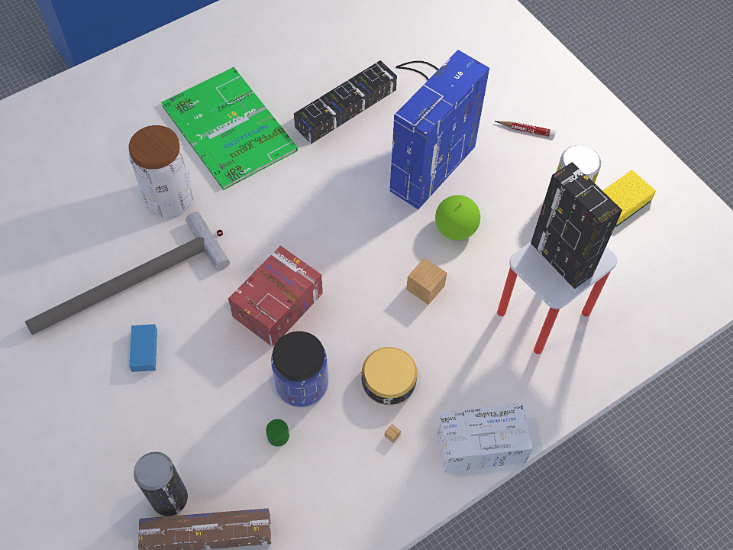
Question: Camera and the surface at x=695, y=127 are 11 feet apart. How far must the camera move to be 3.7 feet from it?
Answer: 7.3 feet

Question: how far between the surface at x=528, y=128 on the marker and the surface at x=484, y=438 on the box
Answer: 2.5 feet

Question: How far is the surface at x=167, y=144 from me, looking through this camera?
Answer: 6.2 feet

